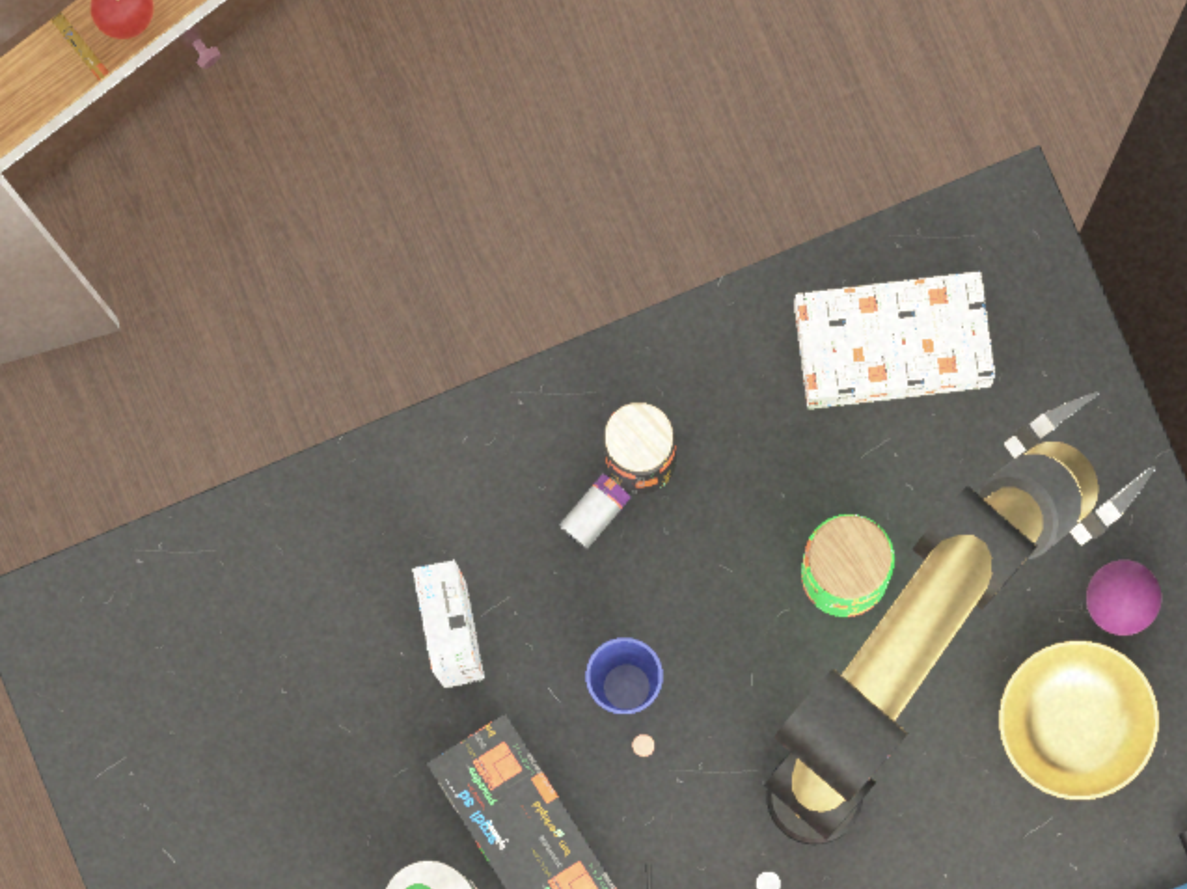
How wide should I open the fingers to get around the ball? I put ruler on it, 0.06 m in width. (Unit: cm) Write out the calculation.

True span: about 6.0 cm (as stated)
Answer: 6.0 cm
